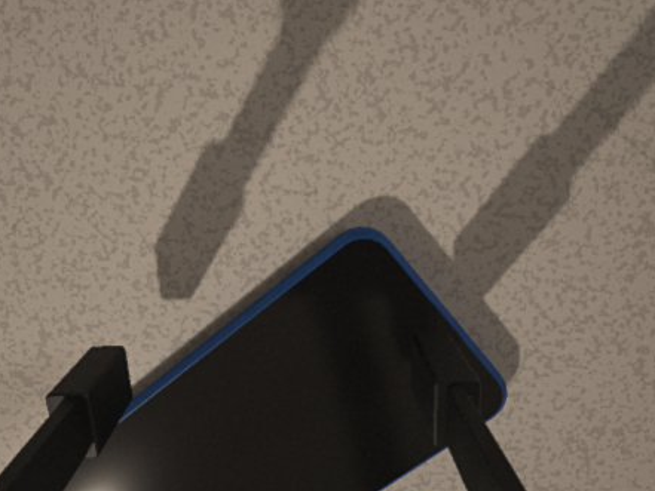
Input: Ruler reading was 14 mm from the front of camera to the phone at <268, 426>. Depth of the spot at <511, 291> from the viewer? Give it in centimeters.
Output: Its depth is about 14.1 centimetres.
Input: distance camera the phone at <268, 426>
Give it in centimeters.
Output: 14 mm can't be right. It looks like about 14.1 centimetres.
